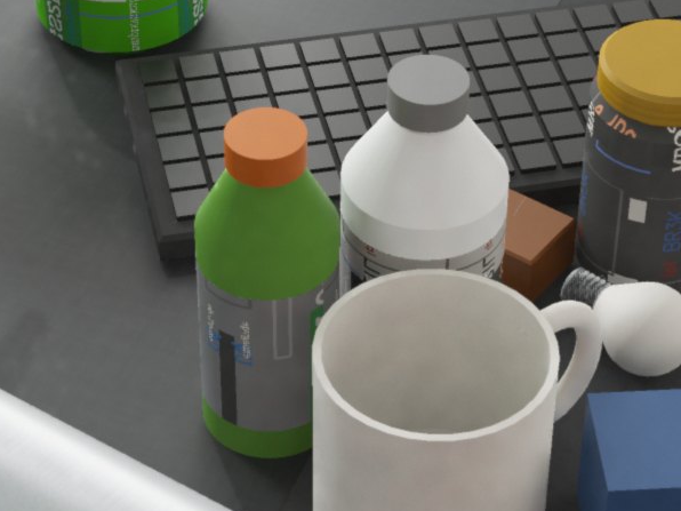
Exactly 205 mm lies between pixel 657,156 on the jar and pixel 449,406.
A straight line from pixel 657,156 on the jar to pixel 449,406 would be 205 mm long.
